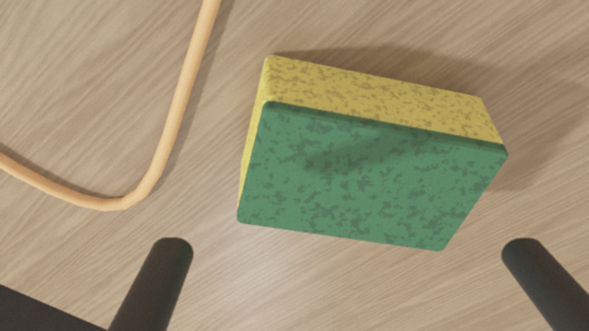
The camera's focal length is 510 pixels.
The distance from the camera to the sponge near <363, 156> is 0.181 meters.
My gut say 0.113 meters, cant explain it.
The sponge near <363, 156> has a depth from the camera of 0.181 meters.
